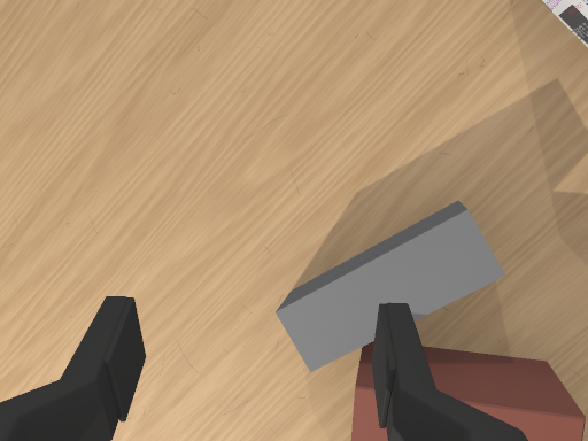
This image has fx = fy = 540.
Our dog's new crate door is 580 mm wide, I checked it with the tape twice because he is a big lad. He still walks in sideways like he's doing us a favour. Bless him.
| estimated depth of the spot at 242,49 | 293 mm. |
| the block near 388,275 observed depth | 254 mm. |
